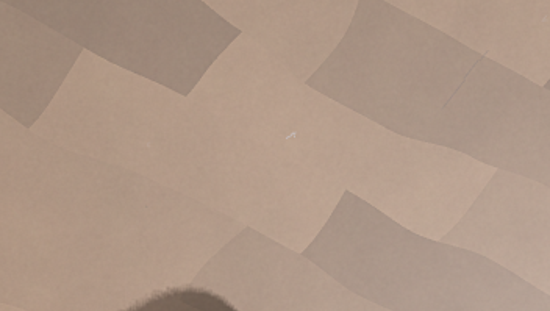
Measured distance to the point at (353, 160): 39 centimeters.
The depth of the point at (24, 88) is 35 centimeters.
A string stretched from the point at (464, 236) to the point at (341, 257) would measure 4 centimeters.
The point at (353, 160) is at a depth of 39 centimeters.
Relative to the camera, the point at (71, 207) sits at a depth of 38 centimeters.
